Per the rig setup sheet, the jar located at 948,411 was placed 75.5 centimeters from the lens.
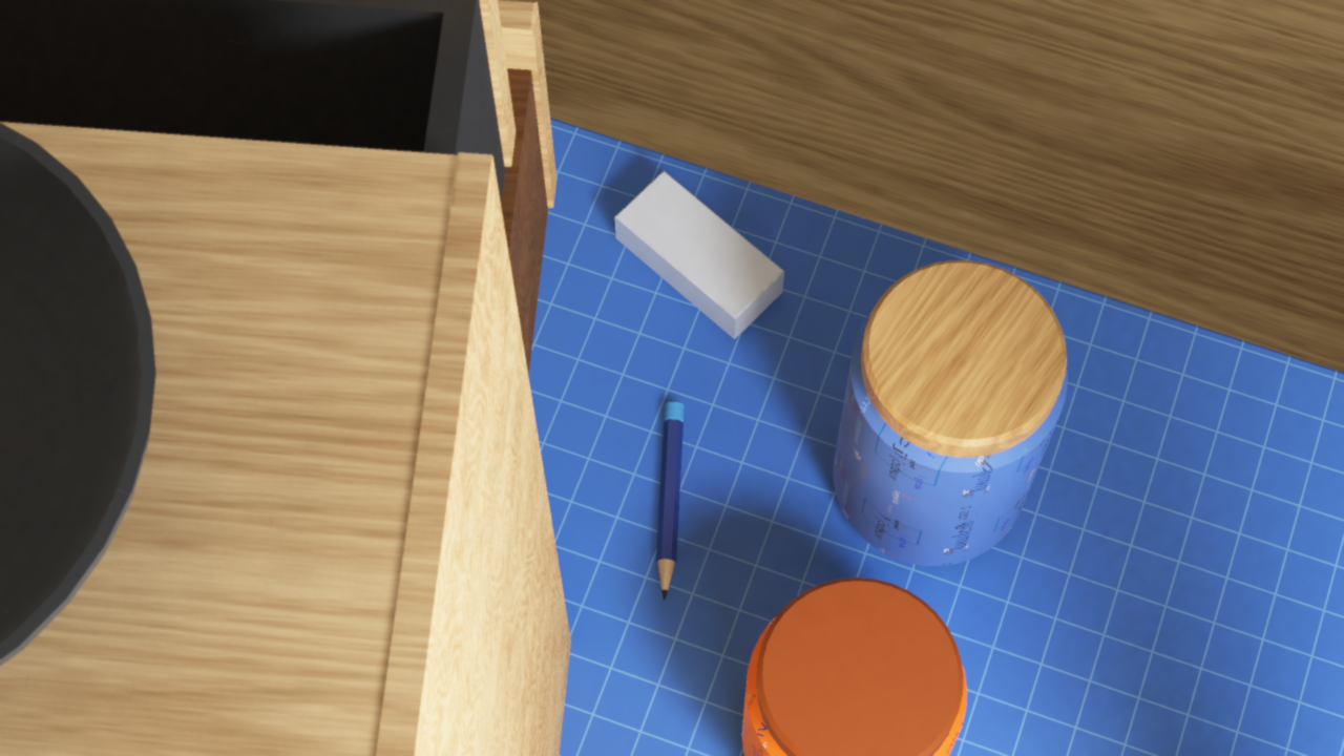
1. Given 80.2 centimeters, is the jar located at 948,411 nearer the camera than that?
Yes.
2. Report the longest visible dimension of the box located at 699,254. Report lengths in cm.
6.8
